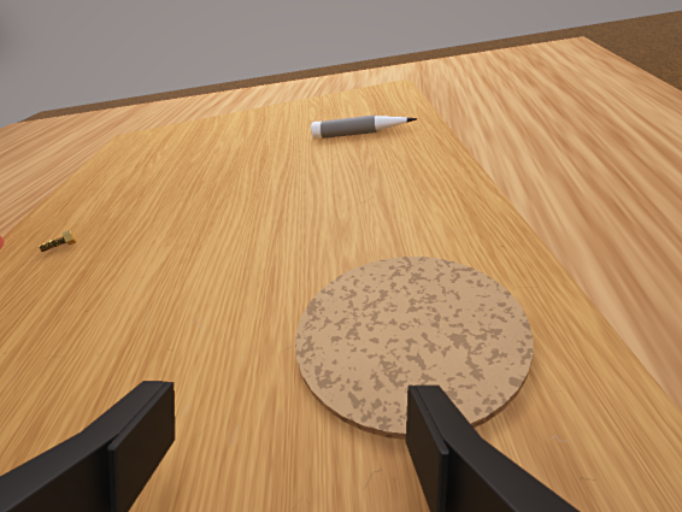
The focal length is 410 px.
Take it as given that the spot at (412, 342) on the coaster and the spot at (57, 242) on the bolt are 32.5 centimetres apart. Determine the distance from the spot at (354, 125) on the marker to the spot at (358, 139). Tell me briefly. I get 1.5 centimetres.
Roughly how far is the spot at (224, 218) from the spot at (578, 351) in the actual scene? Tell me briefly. I get 27.3 centimetres.
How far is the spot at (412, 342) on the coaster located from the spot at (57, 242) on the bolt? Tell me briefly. From what you told me, 32.5 centimetres.
